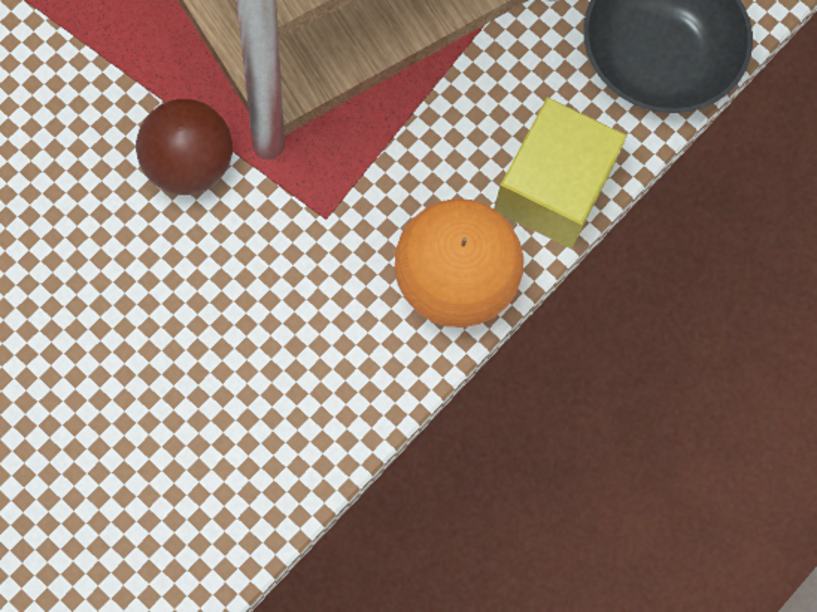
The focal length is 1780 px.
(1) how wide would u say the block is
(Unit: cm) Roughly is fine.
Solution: 5 cm
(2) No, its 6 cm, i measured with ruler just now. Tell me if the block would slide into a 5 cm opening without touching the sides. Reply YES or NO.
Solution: NO
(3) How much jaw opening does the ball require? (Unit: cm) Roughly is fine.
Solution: 6 cm
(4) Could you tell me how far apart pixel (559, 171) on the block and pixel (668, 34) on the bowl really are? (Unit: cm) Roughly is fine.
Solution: 16 cm
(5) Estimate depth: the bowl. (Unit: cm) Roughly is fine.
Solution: 127 cm
